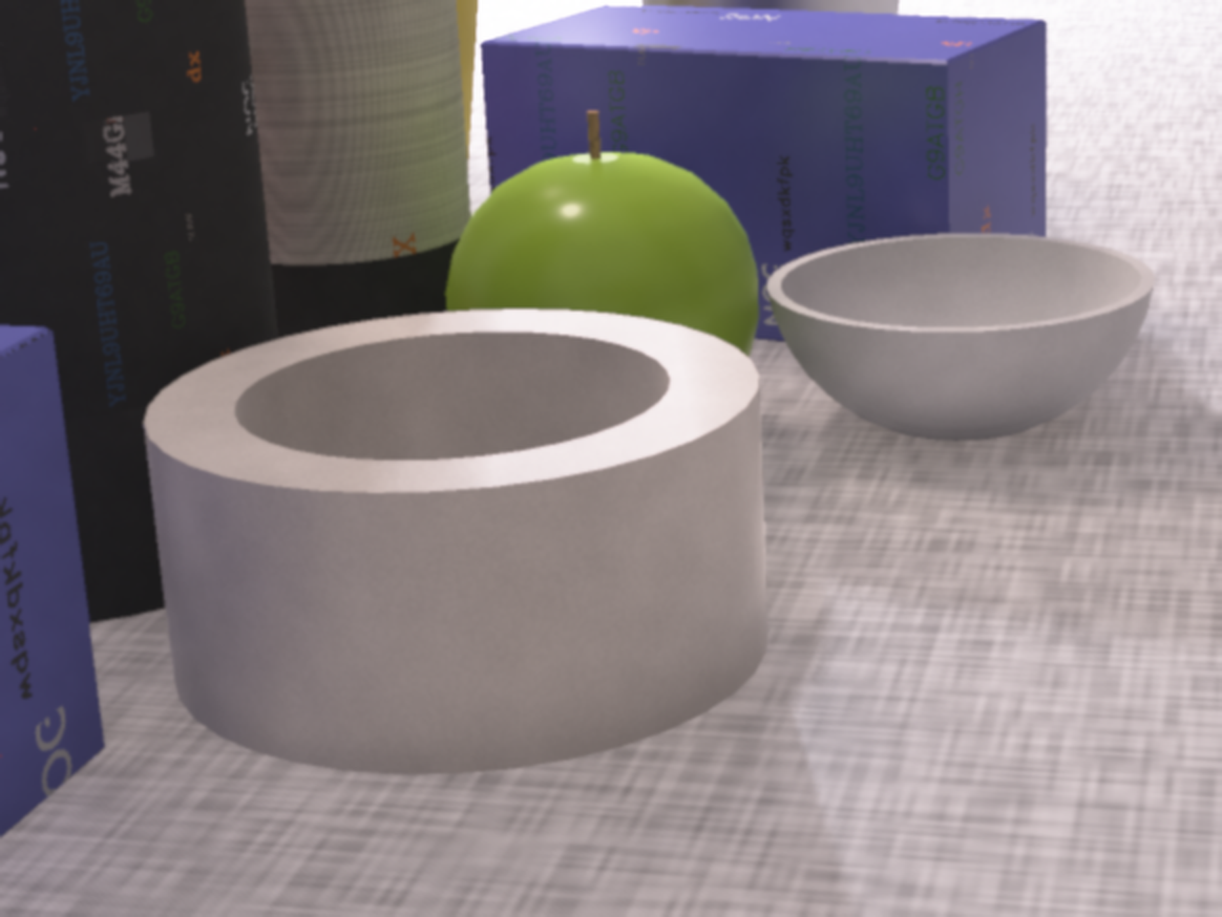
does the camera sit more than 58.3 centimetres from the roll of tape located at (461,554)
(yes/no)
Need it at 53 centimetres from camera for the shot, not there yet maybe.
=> no
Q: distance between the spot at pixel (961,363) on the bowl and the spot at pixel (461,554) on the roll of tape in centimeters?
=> 16.5
